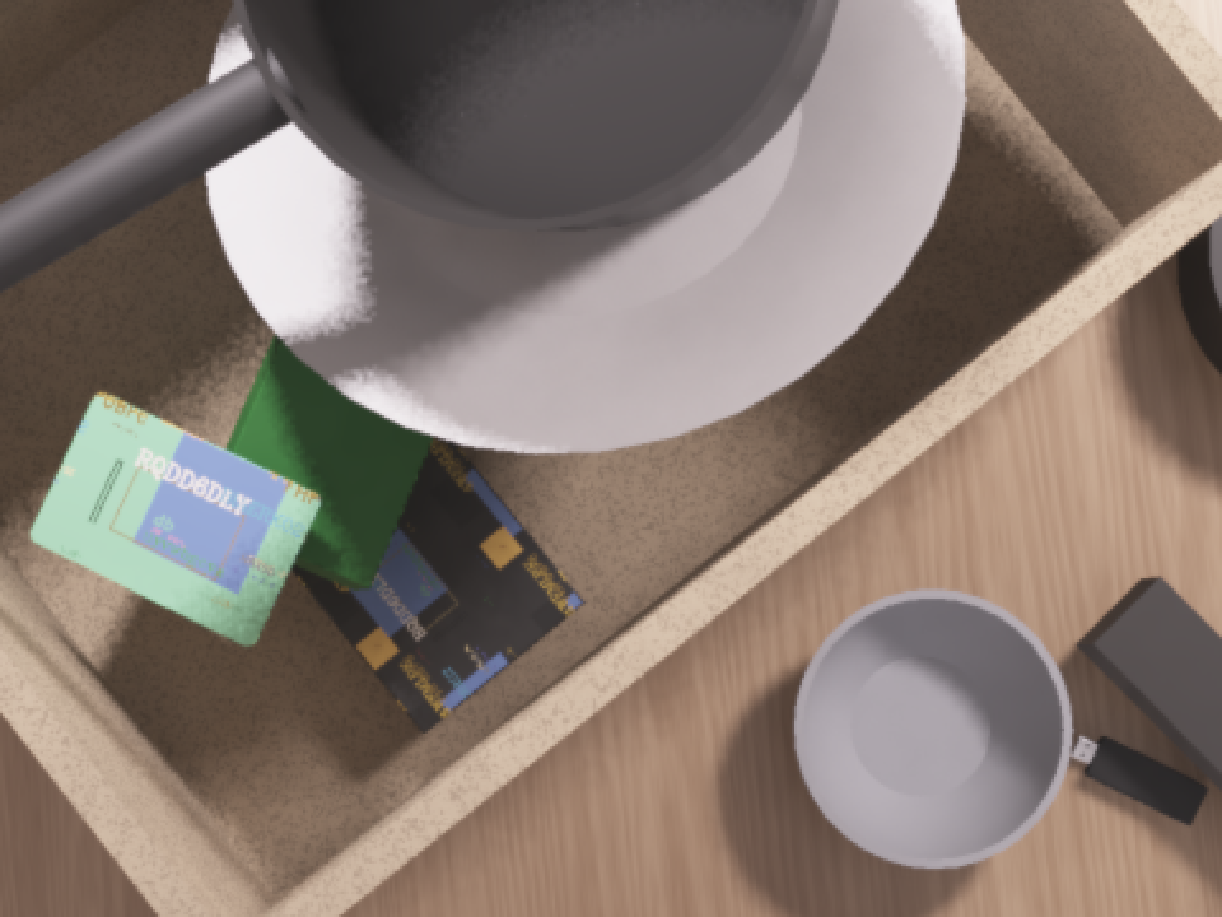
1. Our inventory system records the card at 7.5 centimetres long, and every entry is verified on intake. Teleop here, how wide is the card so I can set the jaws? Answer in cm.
4.7 centimetres
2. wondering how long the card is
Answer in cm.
7.5 centimetres
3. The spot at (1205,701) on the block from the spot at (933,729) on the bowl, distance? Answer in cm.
8.1 centimetres
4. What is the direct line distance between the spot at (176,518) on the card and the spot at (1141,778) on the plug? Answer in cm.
30.3 centimetres
